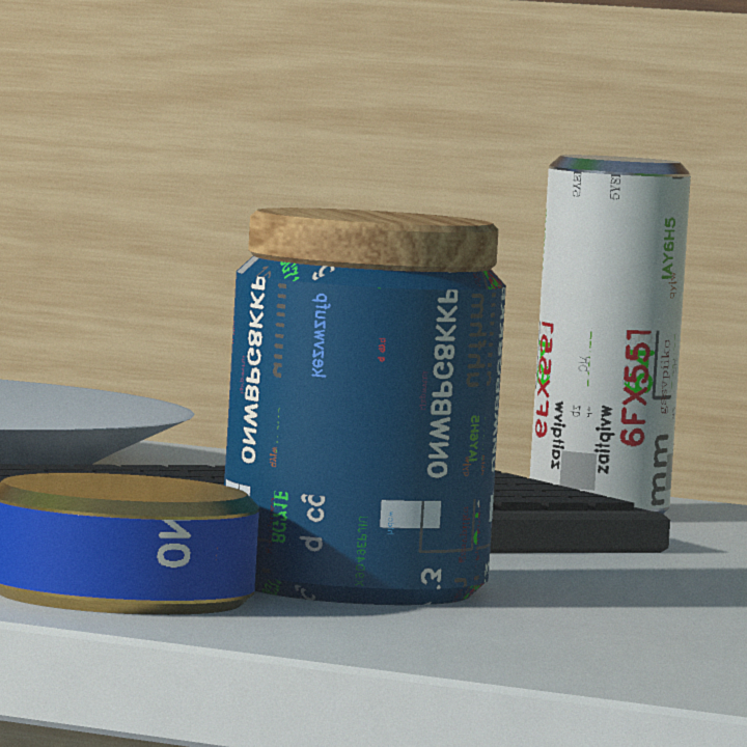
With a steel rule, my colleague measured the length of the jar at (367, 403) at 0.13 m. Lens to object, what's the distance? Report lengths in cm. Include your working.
Physical span ≈ 13.0 cm, as given
Edges: (352, 603), (375, 210)
Span in the image = √((375 - 352)² + (603 - 210)²) = 394 px
Focal length ≈ 5210 px
Distance from the camera = focal length × physical span / span in the image = 5210 × 13.0 / 394 = 171.9 cm
